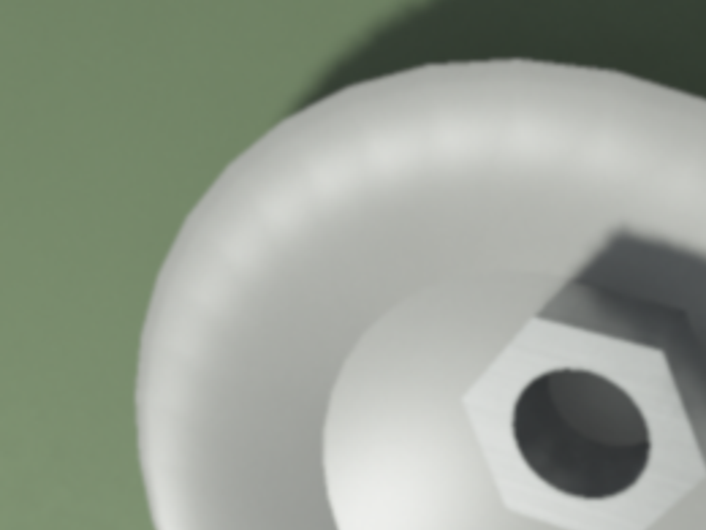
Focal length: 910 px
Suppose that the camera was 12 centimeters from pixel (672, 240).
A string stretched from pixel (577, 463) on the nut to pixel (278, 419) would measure 6 centimeters.
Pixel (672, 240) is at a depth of 12 centimeters.
